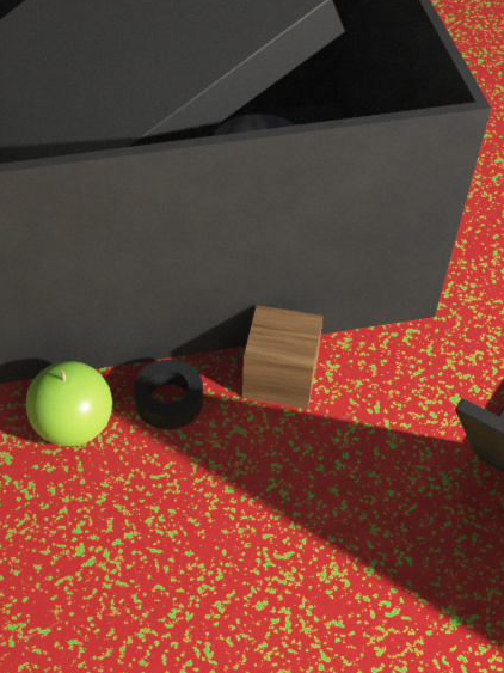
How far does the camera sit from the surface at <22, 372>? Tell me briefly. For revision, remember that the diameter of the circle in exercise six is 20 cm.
Approximately 79.3 cm.
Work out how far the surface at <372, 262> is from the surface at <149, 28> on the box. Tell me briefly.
roughly 24.3 cm
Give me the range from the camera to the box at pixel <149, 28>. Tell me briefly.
Close to 70.7 cm.
